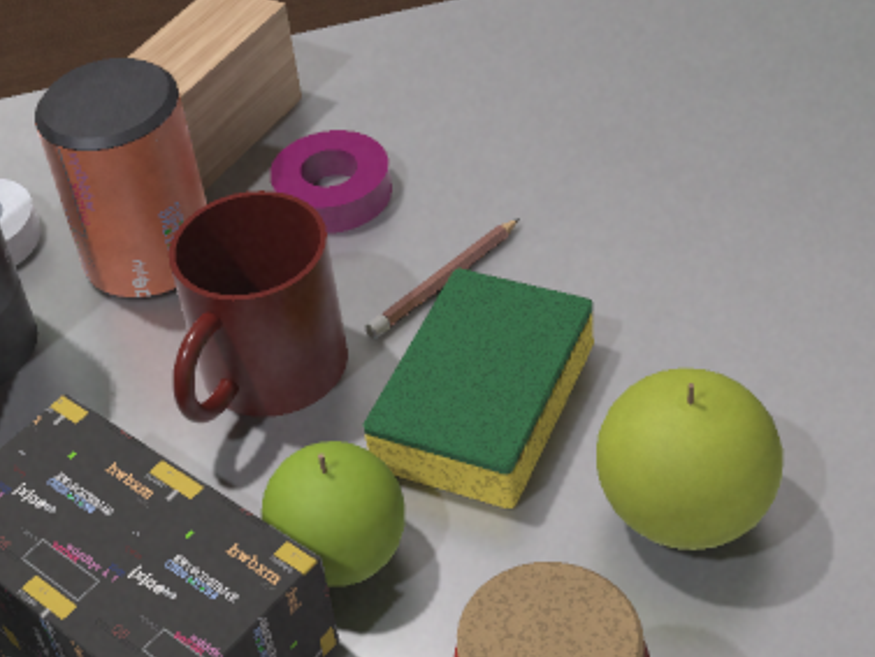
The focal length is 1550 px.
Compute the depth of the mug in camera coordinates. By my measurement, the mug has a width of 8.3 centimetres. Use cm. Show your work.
Physical size ≈ 8.3 cm (given)
Edge pixels: (185, 310), (337, 297)
Size in pixels = √((337 − 185)² + (310 − 297)²) = 153 px
Depth = focal length × physical size ÷ size in pixels = 1550 × 8.3 ÷ 153 = 84.1 cm
